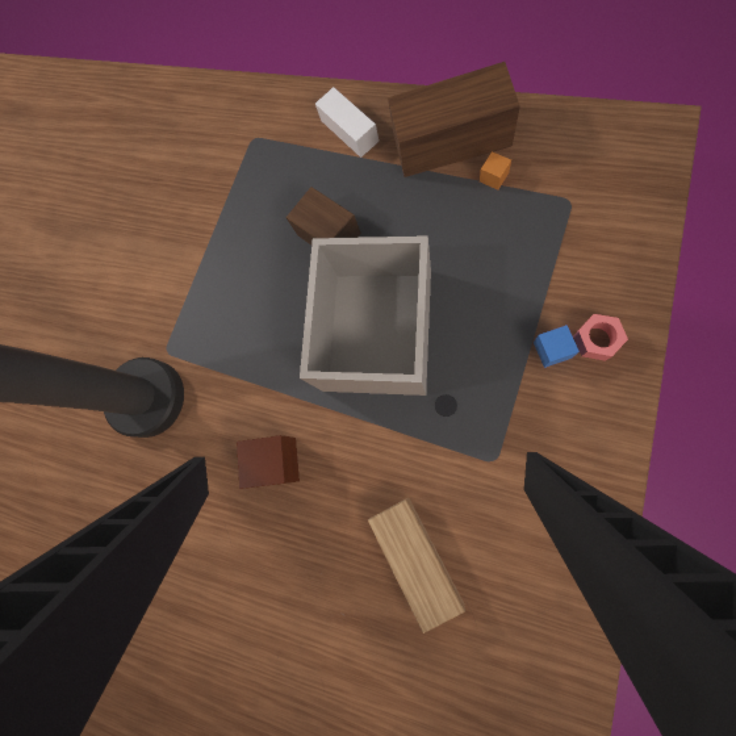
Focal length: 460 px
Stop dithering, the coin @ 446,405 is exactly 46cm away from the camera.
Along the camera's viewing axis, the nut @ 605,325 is 43.9cm out.
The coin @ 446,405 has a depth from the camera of 46cm.
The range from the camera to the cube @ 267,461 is 43.6cm.
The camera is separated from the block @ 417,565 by 41.2cm.
